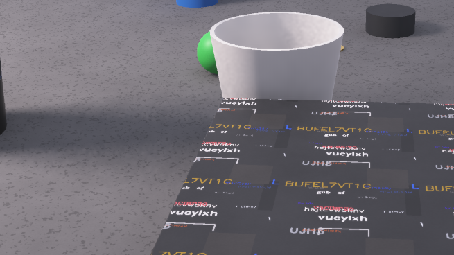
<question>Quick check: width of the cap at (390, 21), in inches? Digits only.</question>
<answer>1.9</answer>
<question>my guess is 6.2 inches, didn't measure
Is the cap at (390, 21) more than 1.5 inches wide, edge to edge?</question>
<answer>yes</answer>
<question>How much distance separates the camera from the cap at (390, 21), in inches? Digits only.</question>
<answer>34</answer>
